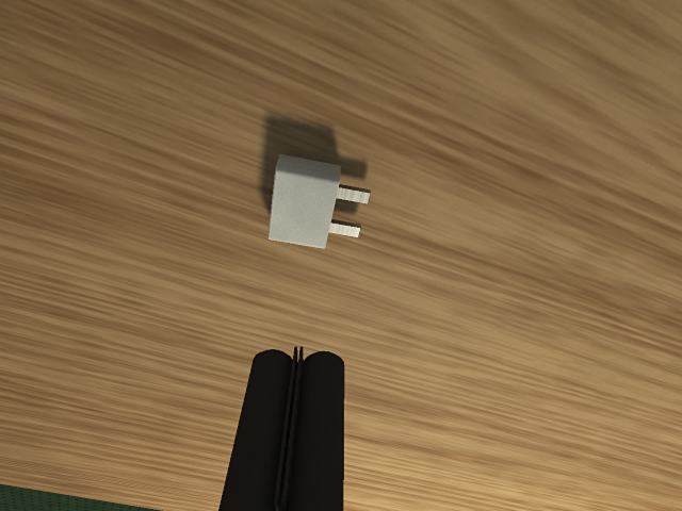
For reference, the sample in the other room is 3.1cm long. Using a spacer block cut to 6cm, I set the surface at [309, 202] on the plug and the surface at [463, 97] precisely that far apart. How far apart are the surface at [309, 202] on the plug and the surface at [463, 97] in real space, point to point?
6cm
